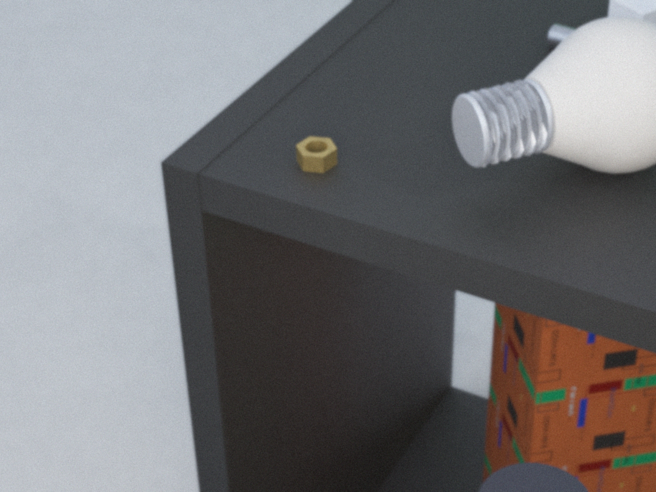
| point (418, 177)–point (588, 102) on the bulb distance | 7 centimeters |
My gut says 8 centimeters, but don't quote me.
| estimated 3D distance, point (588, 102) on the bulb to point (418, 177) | 7 centimeters |
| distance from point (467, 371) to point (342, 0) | 53 centimeters |
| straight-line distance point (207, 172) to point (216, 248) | 4 centimeters |
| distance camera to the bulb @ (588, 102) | 44 centimeters |
